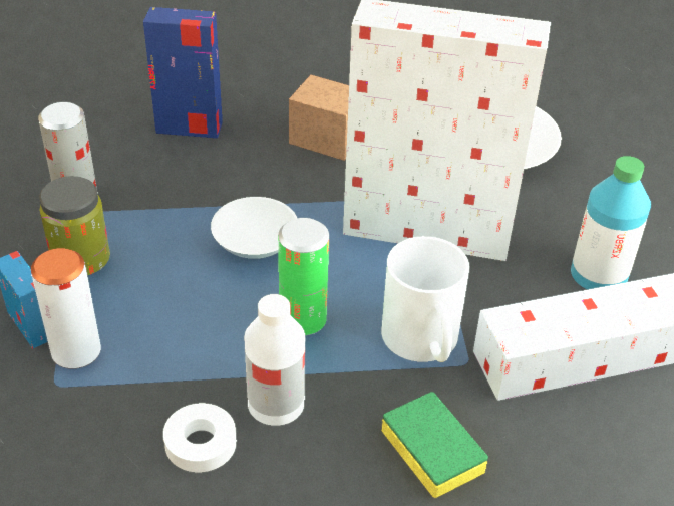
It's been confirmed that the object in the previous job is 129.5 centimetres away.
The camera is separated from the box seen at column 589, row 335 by 107.2 centimetres.
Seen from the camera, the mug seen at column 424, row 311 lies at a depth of 107.4 centimetres.
